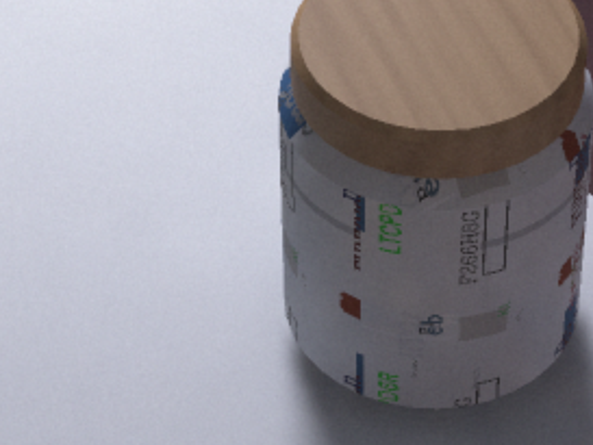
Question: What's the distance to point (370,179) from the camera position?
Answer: About 23.6 in from the camera.

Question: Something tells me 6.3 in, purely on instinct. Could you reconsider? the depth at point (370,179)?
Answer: It's roughly 23.6 in from the lens.

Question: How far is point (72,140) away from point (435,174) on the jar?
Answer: About 6.2 in apart.

